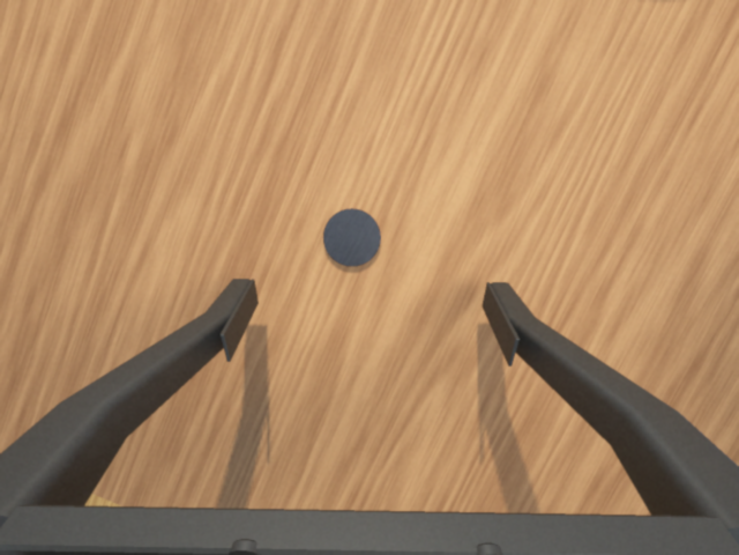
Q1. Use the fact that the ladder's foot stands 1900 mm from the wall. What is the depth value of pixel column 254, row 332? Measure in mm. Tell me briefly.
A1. Seen from the camera, pixel column 254, row 332 lies at a depth of 143 mm.

